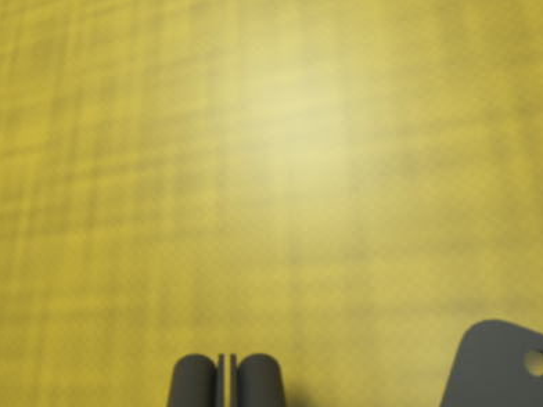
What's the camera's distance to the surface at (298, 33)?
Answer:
11.8 centimetres
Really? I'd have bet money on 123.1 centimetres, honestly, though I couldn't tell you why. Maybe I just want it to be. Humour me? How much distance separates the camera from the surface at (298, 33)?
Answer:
11.8 centimetres
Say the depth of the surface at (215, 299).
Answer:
10.5 centimetres
